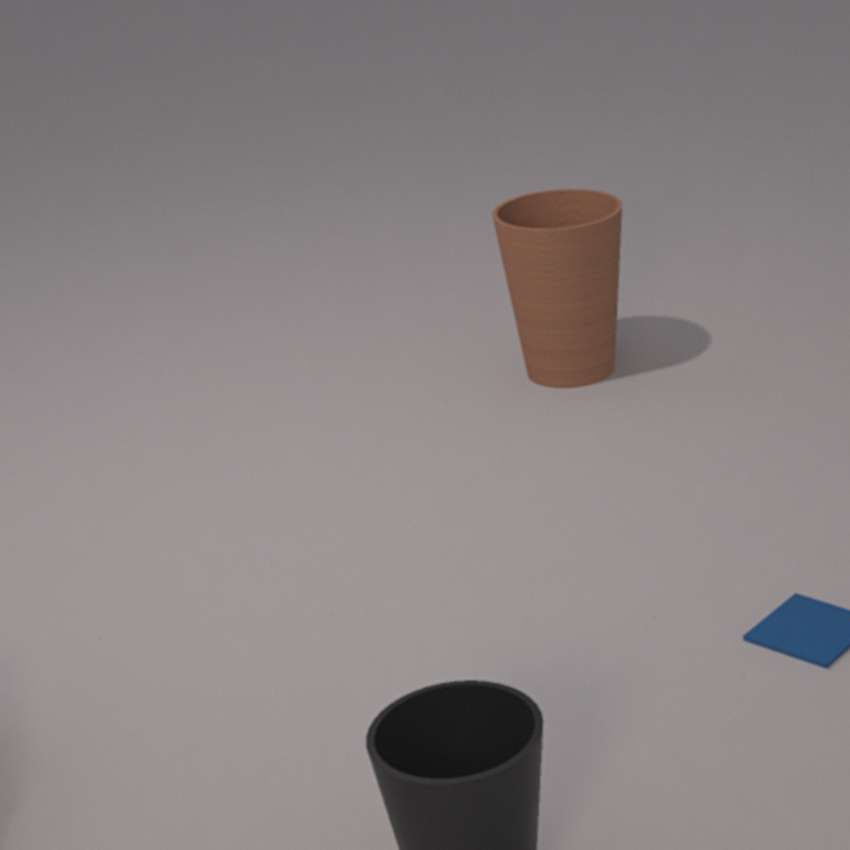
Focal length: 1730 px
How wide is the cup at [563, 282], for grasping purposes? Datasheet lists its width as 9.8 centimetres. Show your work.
True size = 9.8 cm (given)
There's nothing to calculate: the width is 9.8 cm.
